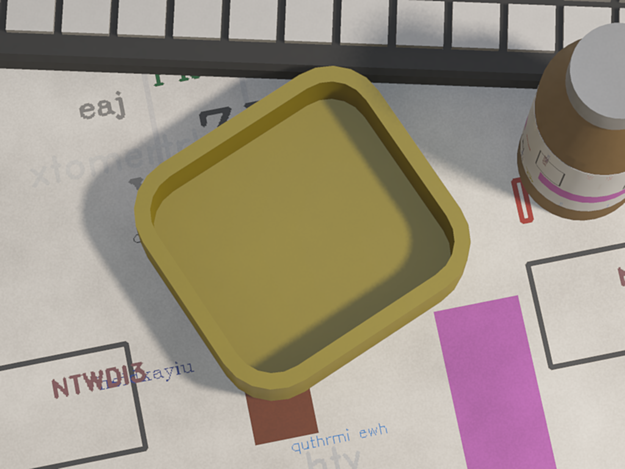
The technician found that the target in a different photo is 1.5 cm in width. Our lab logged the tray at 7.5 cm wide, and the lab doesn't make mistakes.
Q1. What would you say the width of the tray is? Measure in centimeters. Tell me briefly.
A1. Based on your figure, 7.5 cm.

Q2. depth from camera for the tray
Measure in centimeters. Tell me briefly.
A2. That's 65.5 cm.

